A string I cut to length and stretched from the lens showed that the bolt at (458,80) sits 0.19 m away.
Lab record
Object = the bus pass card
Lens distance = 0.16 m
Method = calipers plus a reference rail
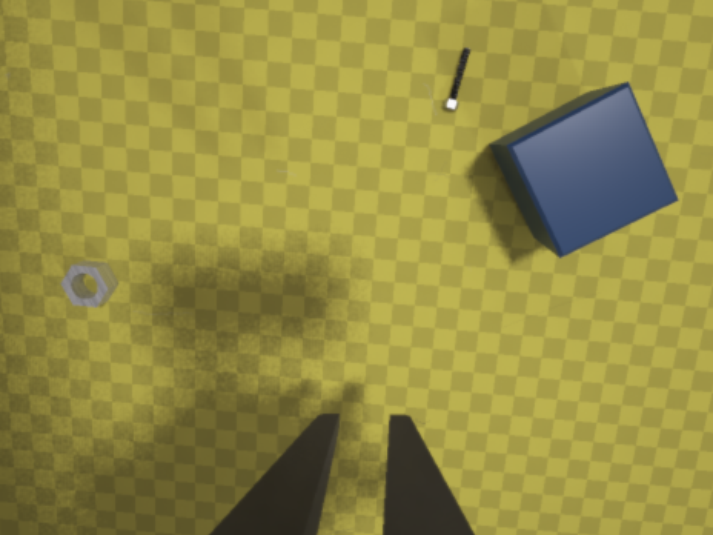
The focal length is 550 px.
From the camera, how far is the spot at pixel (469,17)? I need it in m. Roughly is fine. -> 0.19
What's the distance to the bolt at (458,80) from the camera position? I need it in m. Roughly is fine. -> 0.19
